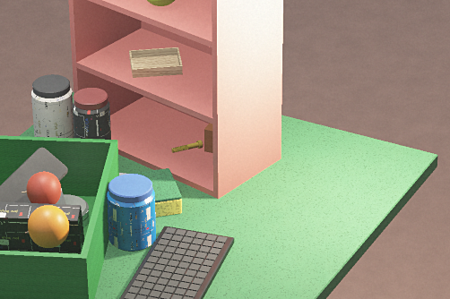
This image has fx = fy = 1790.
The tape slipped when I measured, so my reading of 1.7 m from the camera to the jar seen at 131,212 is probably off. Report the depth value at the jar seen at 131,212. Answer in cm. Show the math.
Actual size ~ 13.5 cm
Endpoints: (130, 174), (132, 250)
Apparent size = sqrt((132 - 130)**2 + (250 - 174)**2) = 76 px
Depth = focal length * actual size / apparent size = 1790 * 13.5 / 76 = 318.0 cm
